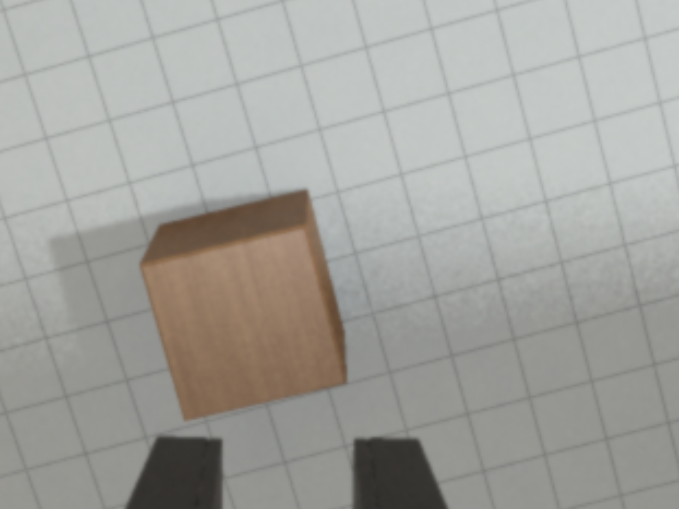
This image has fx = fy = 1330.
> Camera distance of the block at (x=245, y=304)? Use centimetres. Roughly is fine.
24 cm
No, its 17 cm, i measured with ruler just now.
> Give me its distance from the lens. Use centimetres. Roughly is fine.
17 cm
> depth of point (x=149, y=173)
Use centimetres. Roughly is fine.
19 cm
